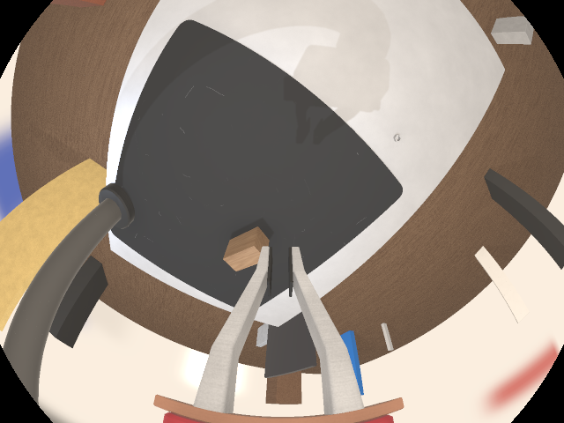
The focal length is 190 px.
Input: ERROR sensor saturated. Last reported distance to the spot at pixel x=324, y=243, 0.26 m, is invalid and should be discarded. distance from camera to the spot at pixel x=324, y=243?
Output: 0.31 m
